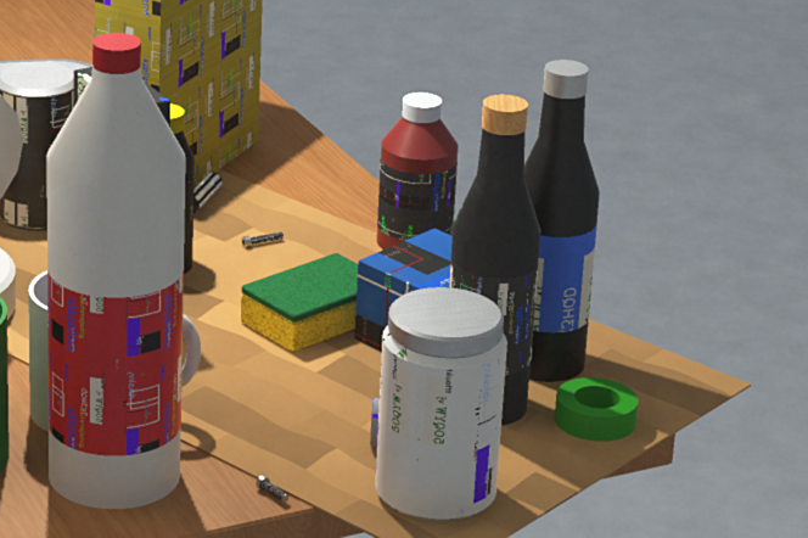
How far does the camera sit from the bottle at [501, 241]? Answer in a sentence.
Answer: Along the camera's viewing axis, the bottle at [501, 241] is 1.78 metres out.
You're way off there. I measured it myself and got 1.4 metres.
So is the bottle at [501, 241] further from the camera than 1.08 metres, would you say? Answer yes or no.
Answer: yes
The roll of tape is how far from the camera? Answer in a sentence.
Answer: The roll of tape is at a depth of 1.43 metres.
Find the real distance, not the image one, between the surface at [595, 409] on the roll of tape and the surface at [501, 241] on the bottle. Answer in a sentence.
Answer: The segment joining the surface at [595, 409] on the roll of tape and the surface at [501, 241] on the bottle has a length of 0.11 metres.
